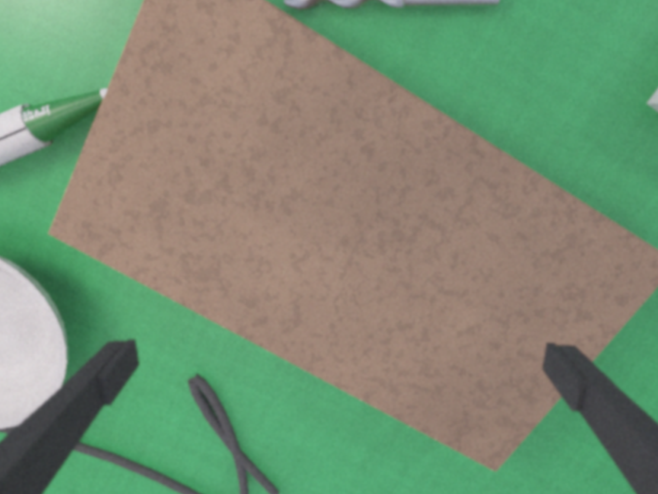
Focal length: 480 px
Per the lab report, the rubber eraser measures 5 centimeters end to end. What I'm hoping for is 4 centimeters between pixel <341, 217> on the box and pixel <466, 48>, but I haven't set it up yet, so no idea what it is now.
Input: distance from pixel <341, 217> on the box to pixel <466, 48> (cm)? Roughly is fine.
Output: 9 centimeters.
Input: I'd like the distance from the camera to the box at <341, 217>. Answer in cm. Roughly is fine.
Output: 20 centimeters.
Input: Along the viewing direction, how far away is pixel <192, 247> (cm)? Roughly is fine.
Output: 20 centimeters.
